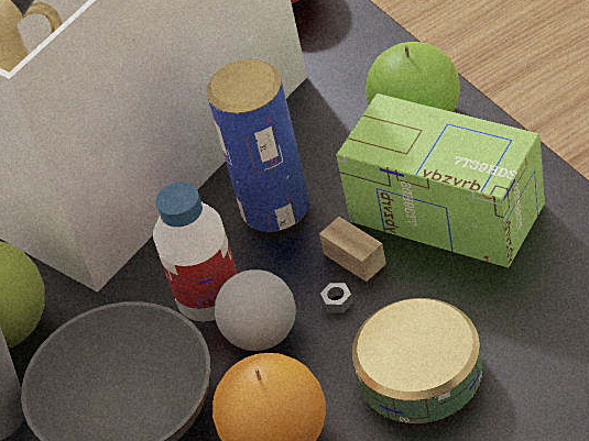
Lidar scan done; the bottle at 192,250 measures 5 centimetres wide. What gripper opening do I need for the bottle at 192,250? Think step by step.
Actual size = 5.0 cm (as stated)
No estimate is needed, so the answer is 5.0 cm.
